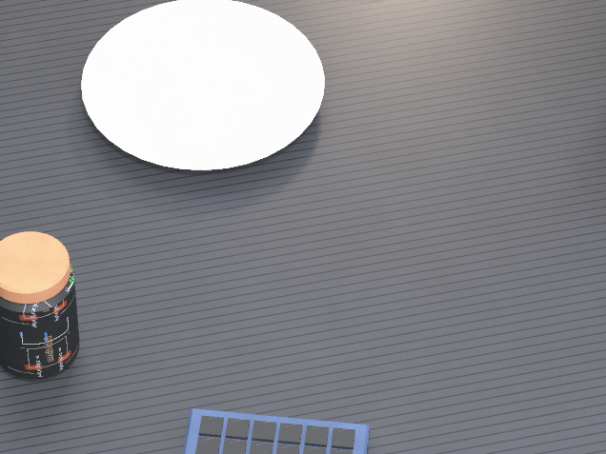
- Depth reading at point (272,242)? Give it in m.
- Roughly 2 meters from the viewpoint.
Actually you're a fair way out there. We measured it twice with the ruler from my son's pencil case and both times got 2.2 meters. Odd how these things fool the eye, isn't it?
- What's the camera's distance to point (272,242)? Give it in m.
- You said it's 2.2 meters.
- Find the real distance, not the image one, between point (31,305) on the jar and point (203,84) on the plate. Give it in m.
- Straight line: 0.37 meters.
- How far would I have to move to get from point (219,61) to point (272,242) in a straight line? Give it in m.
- It comes to 0.22 meters.
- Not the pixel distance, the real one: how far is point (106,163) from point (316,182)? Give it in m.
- 0.19 meters
